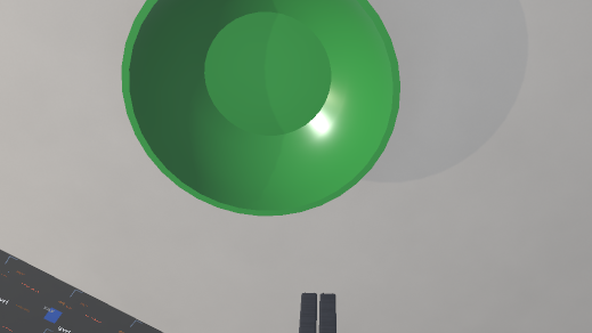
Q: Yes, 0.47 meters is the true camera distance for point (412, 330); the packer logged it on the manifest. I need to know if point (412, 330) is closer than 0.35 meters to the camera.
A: No.
